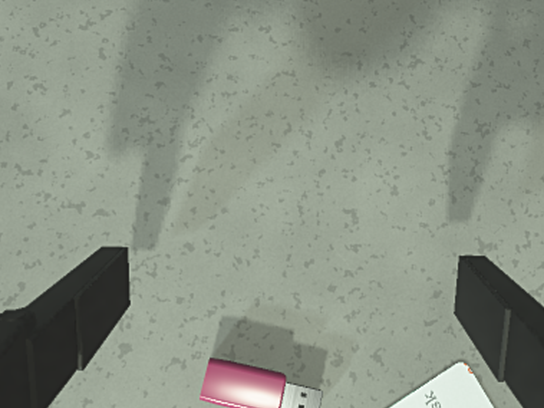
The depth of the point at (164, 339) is 0.178 meters.
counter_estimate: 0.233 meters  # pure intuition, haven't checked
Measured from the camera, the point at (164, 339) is 0.178 meters away.
